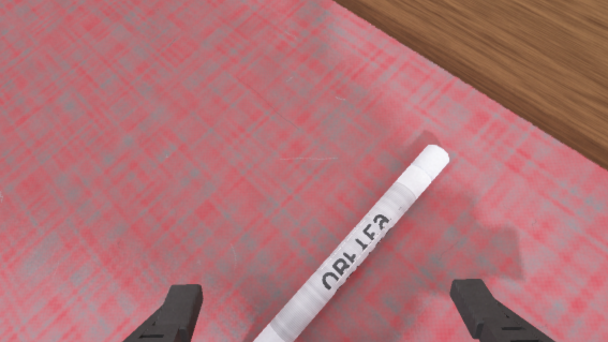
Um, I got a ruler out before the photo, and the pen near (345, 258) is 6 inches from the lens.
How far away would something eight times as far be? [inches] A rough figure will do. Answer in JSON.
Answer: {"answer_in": 48}
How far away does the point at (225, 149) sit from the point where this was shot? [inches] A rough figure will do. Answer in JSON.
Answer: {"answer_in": 8}
